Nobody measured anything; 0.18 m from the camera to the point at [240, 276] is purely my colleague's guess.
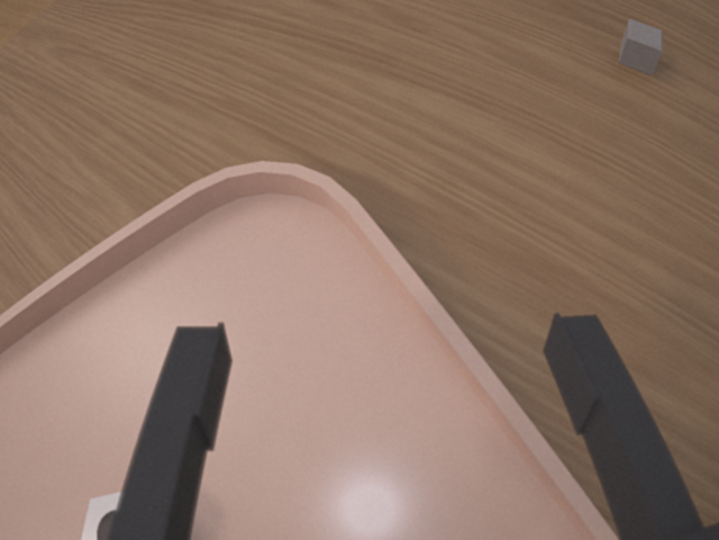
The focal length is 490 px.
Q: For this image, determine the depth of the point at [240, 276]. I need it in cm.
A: 19.8 cm
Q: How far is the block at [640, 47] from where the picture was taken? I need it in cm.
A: 22.1 cm
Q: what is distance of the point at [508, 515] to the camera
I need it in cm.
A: 14.8 cm
